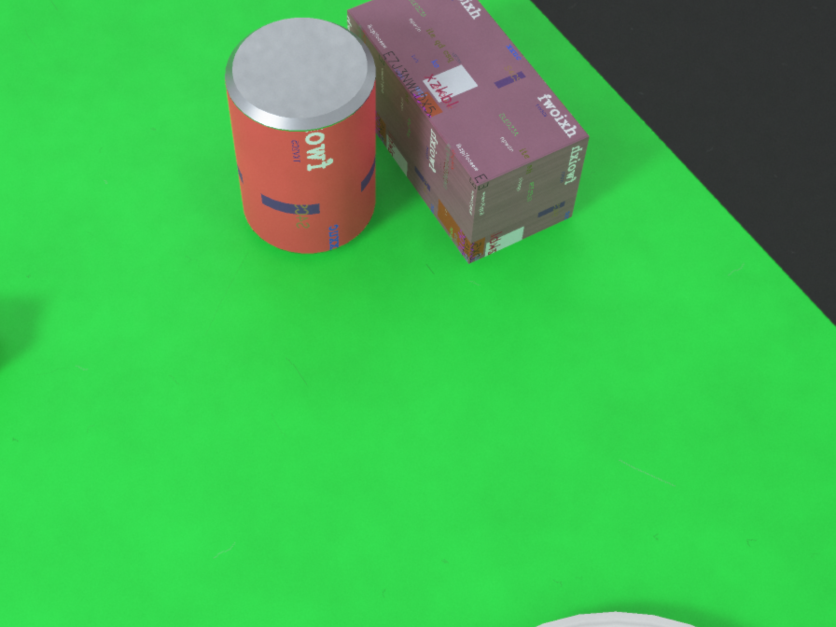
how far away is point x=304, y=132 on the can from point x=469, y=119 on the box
97 millimetres
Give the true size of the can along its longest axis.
125 millimetres
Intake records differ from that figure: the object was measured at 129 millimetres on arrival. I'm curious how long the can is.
129 millimetres
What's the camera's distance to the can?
634 millimetres
